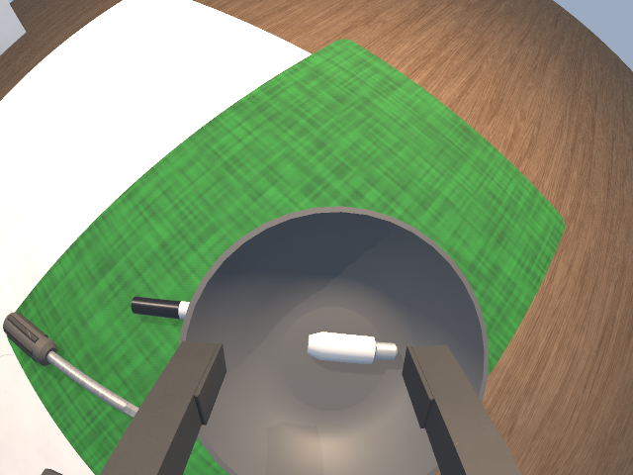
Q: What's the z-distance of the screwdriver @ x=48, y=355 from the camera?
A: 14.4 cm
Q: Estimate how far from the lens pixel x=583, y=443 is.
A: 93.2 cm
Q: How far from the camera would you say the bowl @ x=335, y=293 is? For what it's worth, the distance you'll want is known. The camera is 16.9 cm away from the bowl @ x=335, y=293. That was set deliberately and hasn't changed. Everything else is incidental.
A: 16.9 cm
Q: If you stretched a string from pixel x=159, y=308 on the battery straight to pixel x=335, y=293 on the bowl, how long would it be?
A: 9.4 cm
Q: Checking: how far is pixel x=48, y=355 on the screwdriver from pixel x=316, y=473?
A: 16.1 cm
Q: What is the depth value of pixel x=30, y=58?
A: 127.8 cm
